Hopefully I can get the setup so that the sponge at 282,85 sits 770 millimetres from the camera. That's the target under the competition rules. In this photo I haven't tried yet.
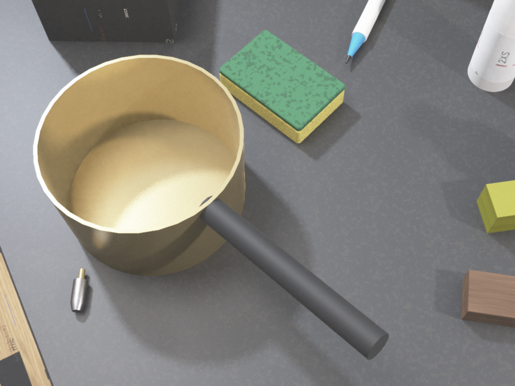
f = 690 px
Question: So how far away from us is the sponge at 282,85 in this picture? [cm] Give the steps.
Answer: Physical size ~ 7.3 cm
Edge pixels: (259, 114), (303, 55)
Apparent size = sqrt((303 - 259)**2 + (114 - 55)**2) = 74 px
Distance = focal length * physical size / apparent size = 690 * 7.3 / 74 = 68.1 cm
